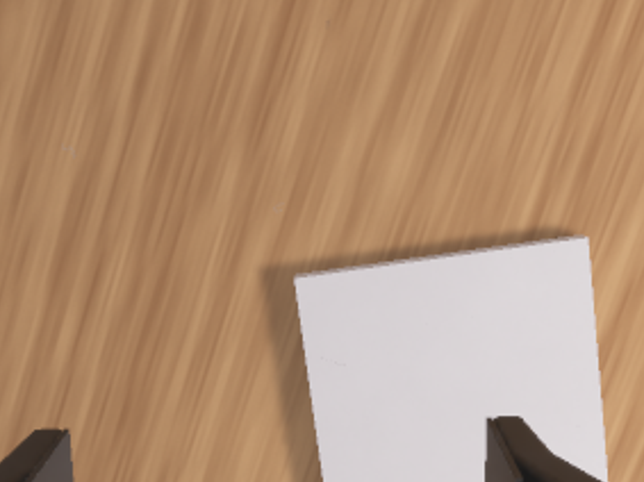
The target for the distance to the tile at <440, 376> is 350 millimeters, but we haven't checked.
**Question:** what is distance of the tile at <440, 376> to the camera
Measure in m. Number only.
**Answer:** 0.27

